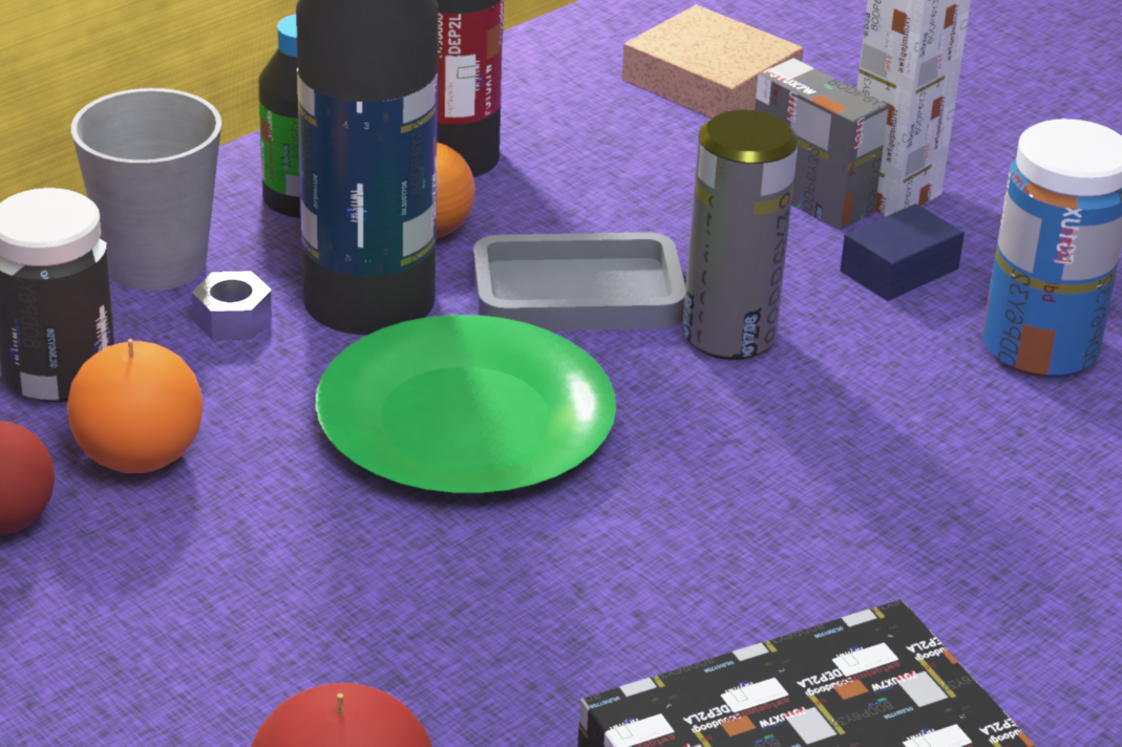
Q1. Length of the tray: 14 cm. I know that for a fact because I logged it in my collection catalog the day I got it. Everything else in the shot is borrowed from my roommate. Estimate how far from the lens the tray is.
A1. 165 cm

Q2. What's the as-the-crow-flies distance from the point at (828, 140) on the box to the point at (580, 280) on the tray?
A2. 20 cm

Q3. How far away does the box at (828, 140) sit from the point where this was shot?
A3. 169 cm

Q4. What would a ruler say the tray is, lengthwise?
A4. 14 cm

